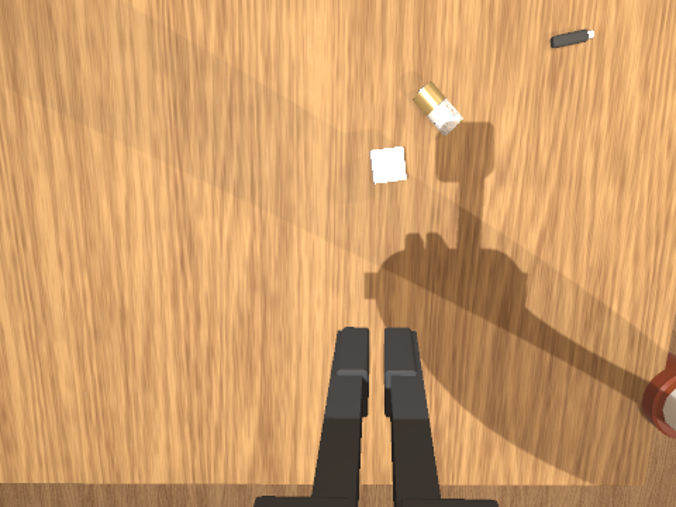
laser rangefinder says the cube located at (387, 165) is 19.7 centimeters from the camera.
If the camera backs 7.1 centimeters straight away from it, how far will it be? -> 26.8 centimeters
